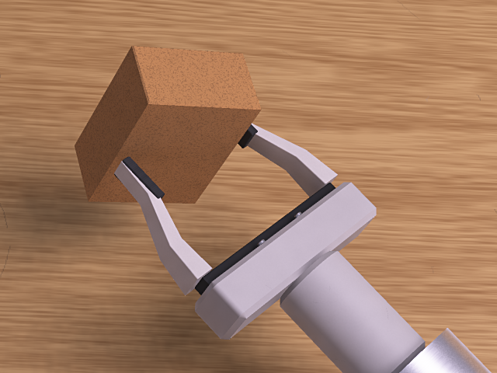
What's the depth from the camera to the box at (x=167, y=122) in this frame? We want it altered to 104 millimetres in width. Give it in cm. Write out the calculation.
True span ≈ 9.4 cm
Edges: (86, 123), (250, 126)
Span in pixels = √((250 - 86)² + (126 - 123)²) = 164 px
Focal length ≈ 1550 px
Distance = focal length · true span / span in pixels = 1550 · 9.4 / 164 = 88.8 cm
